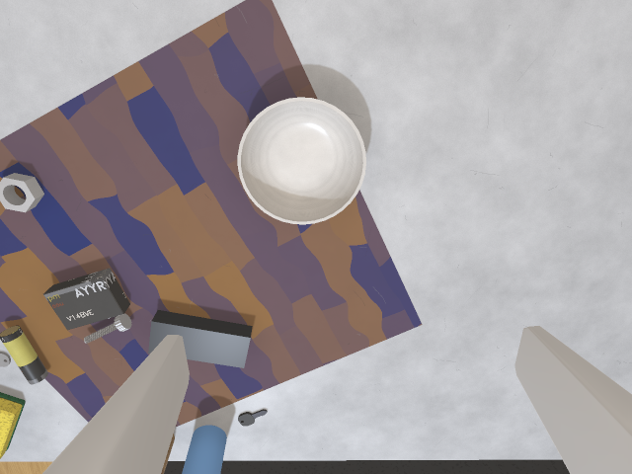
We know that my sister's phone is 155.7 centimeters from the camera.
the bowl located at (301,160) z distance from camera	40.7 centimeters
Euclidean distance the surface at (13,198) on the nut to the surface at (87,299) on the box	12.2 centimeters
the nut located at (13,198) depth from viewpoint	40.5 centimeters
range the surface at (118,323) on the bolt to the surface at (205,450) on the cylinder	19.6 centimeters
